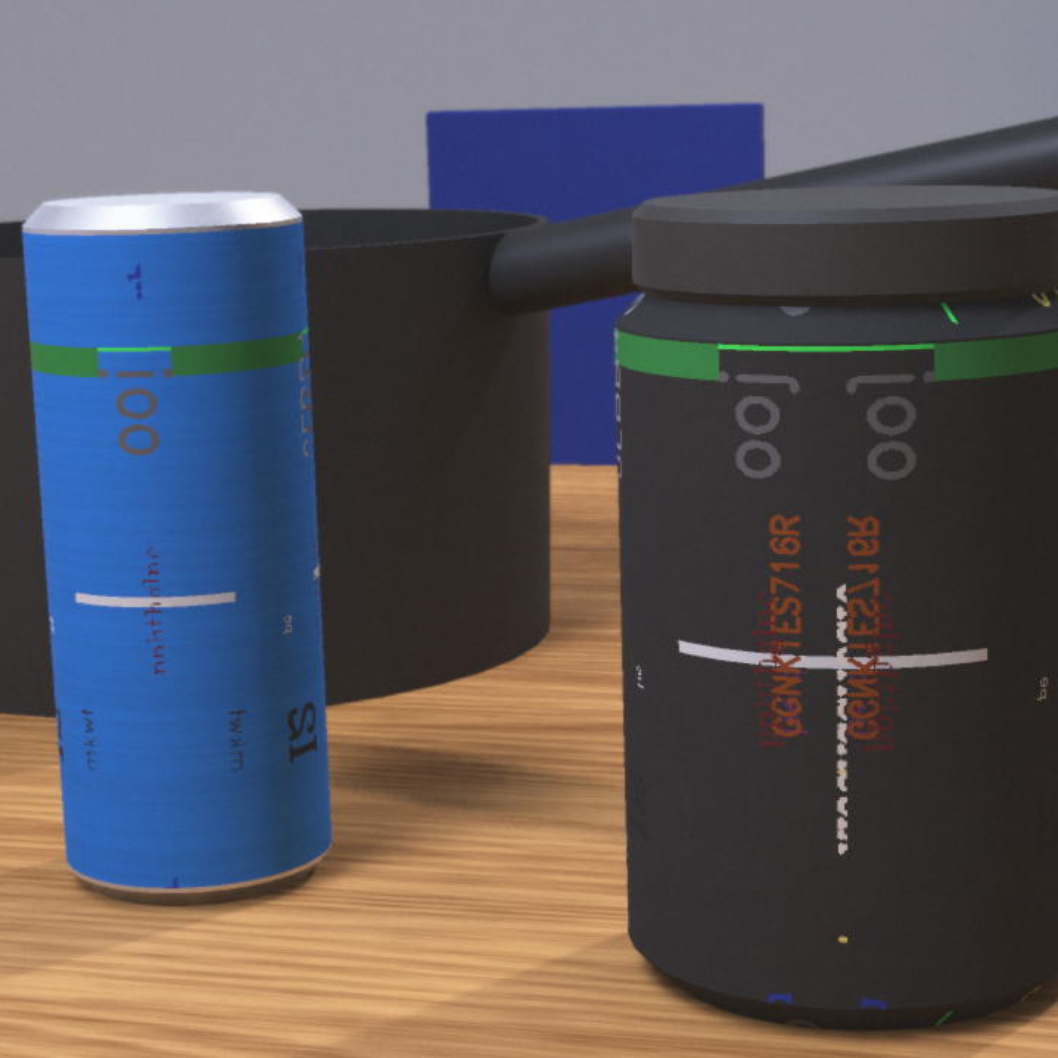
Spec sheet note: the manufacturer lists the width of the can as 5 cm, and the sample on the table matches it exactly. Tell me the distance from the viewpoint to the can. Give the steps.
True size = 5.0 cm (your figure)
Edge pixels: (46, 555), (317, 543)
Size in pixels = sqrt((317 - 46)^2 + (555 - 543)^2) = 271 px
Focal length: about 2480 px
Distance = focal length * true size / size in pixels = 2480 * 5.0 / 271 = 45.8 cm
